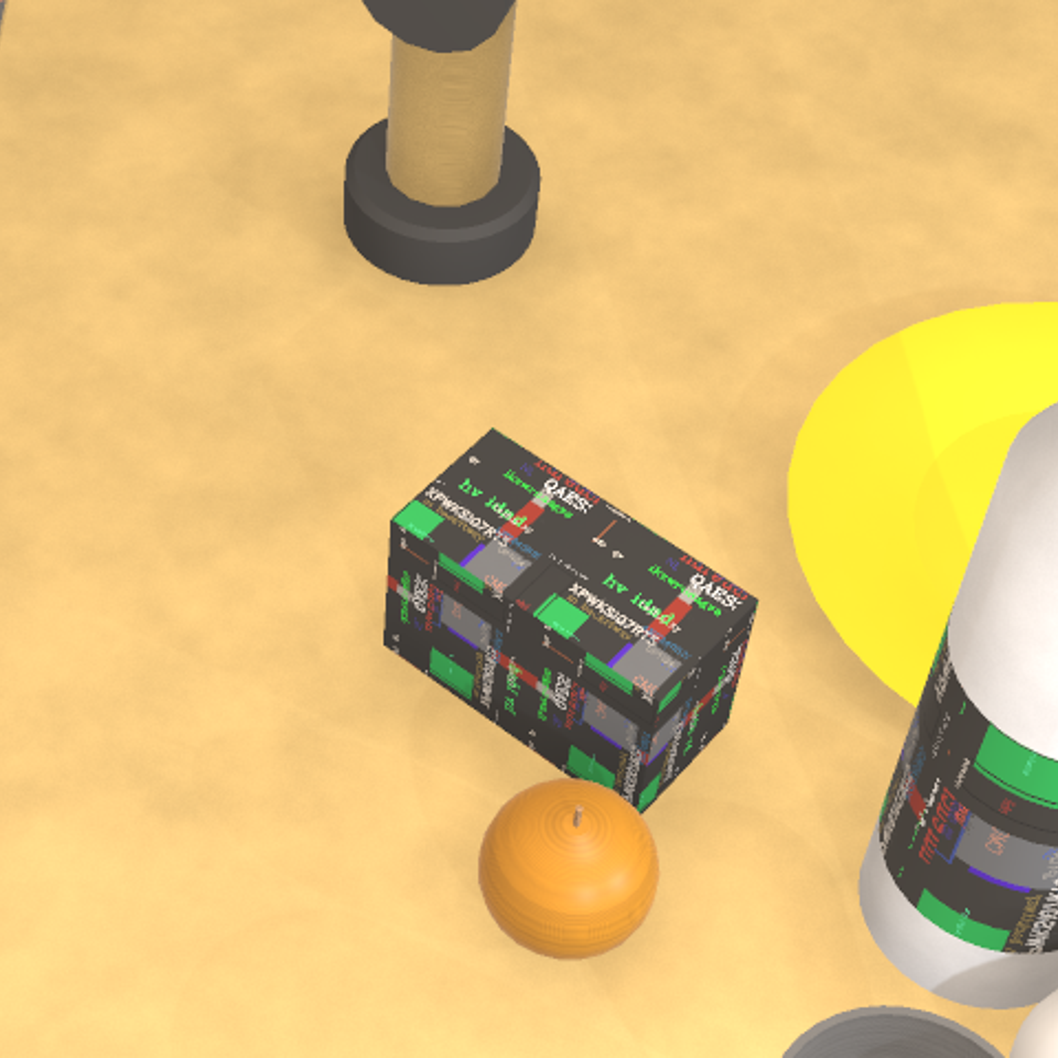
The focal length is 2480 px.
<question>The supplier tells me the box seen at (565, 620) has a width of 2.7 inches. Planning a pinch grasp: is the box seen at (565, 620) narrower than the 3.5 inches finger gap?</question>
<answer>Yes</answer>
